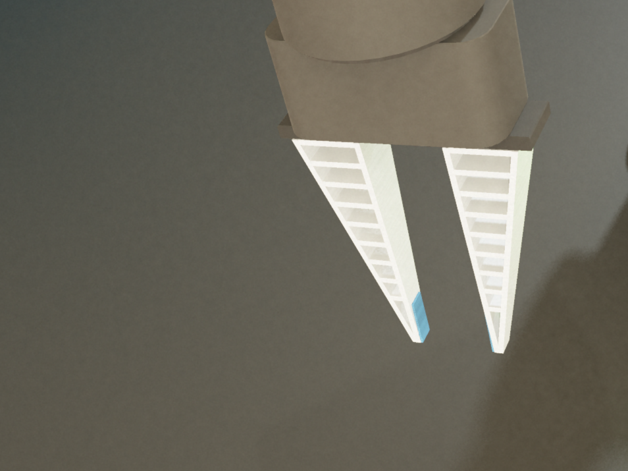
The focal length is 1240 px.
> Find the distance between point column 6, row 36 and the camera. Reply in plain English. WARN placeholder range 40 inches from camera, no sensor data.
In camera coordinates, point column 6, row 36 has a depth of 53.5 inches.
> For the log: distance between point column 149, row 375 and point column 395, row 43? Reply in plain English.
A straight line from point column 149, row 375 to point column 395, row 43 would be 23.8 inches long.
